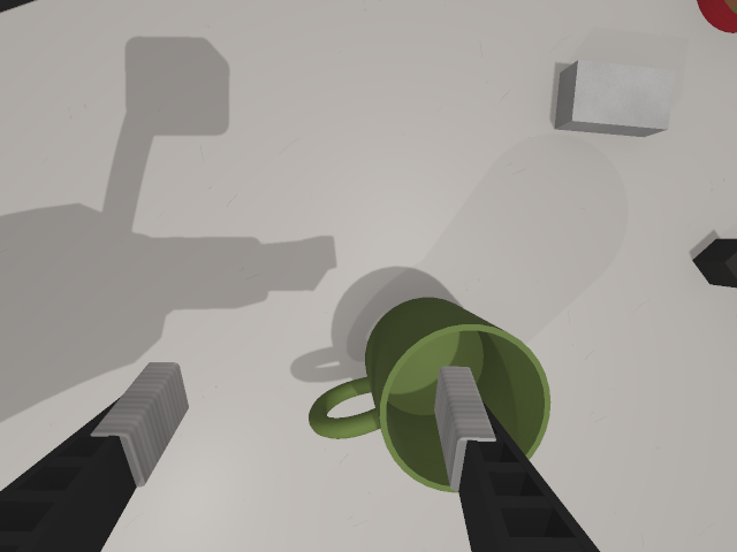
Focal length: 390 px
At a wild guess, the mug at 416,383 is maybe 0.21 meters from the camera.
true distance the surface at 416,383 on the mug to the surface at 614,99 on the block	0.216 meters
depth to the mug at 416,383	0.261 meters
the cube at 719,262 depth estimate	0.257 meters
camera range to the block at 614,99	0.239 meters
